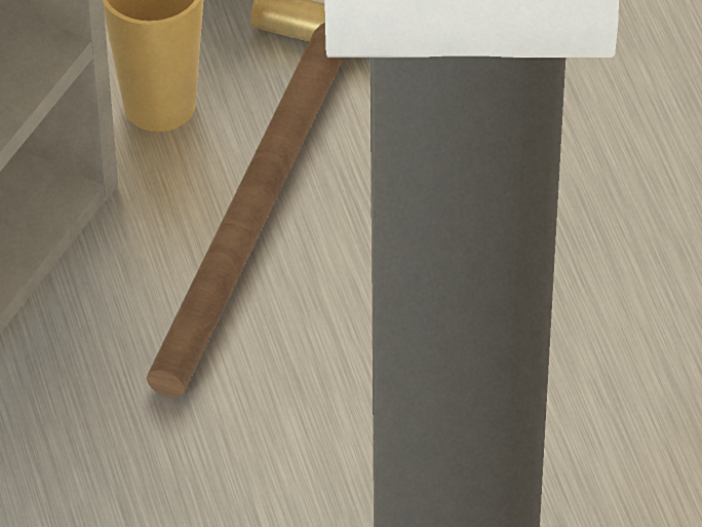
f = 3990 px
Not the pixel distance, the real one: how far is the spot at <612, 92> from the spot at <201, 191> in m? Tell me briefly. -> Roughly 0.27 metres.
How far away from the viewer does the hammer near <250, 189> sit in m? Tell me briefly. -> Estimated at 2.48 metres.
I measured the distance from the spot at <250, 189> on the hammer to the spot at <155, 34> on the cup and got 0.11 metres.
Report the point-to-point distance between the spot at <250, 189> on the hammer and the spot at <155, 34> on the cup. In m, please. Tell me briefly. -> Based on your figure, 0.11 metres.
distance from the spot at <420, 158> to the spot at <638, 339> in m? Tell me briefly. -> I get 0.72 metres.
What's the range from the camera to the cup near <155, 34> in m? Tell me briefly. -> 2.39 metres from the camera.
